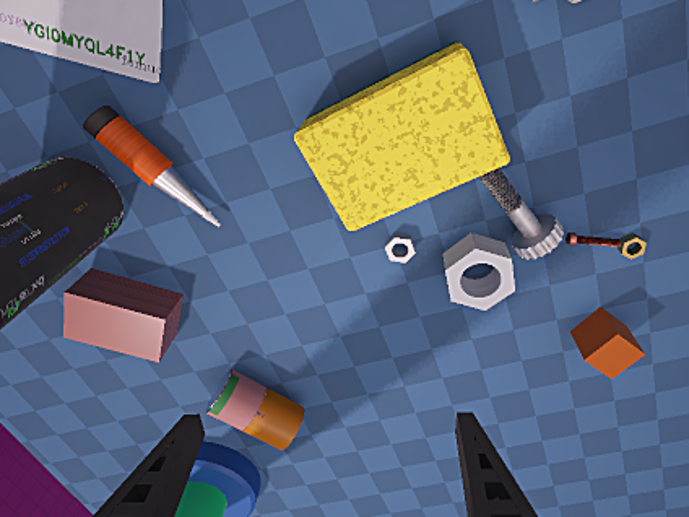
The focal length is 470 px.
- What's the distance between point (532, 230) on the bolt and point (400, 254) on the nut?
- 7.9 centimeters
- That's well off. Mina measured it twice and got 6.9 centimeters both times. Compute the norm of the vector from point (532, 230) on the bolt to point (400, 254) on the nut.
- Straight line: 6.9 centimeters.
